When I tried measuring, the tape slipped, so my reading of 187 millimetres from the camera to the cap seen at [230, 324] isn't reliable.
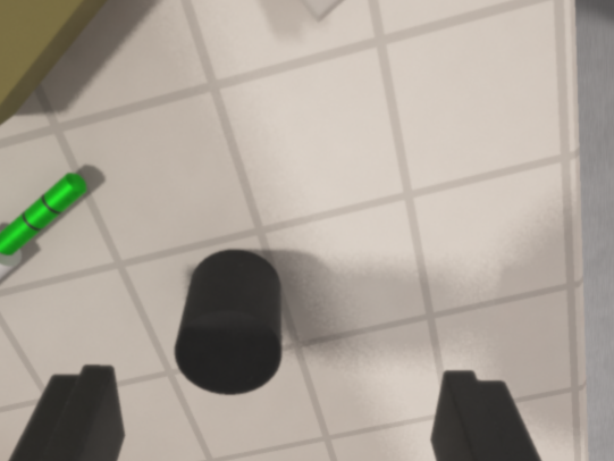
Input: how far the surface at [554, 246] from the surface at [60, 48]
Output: 136 millimetres
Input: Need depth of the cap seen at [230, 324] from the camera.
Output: 135 millimetres
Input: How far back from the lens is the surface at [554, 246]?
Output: 163 millimetres
